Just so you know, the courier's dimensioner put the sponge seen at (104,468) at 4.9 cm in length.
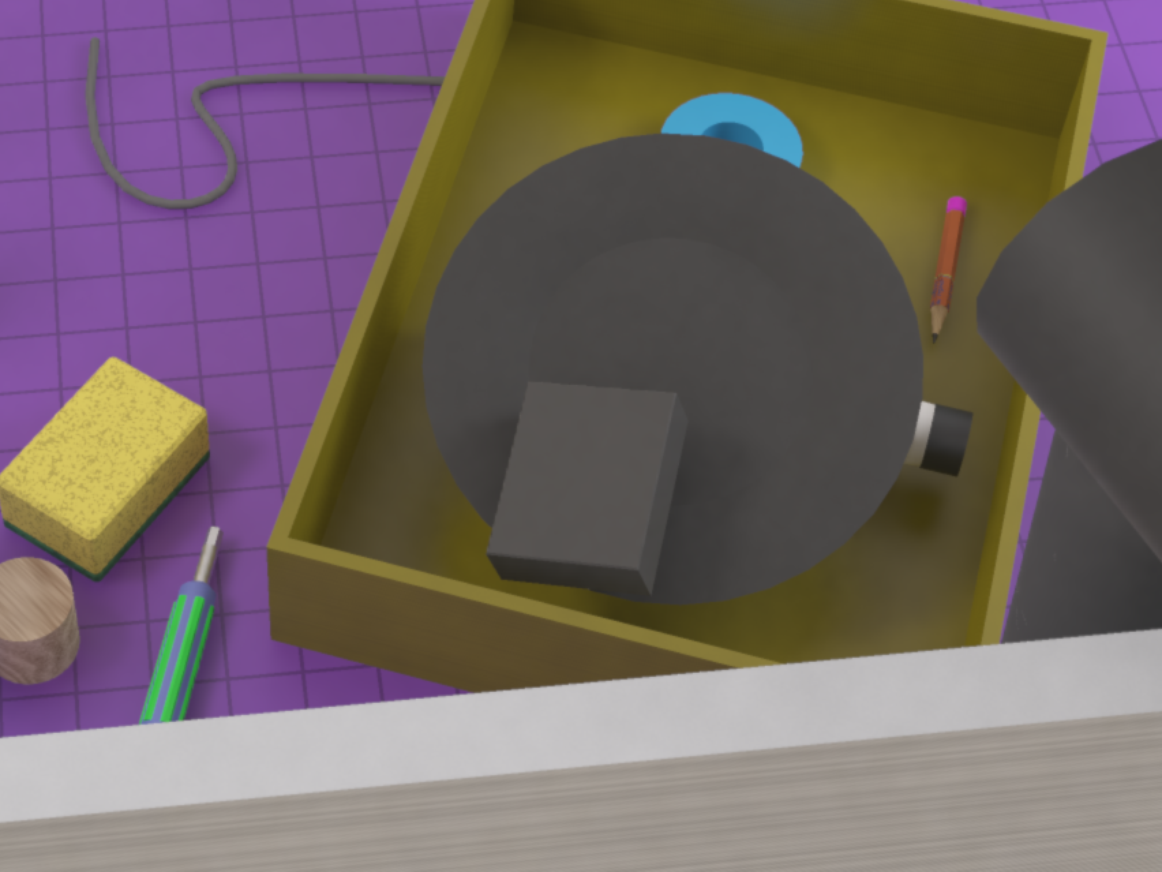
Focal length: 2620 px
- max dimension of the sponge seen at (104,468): 4.9 cm
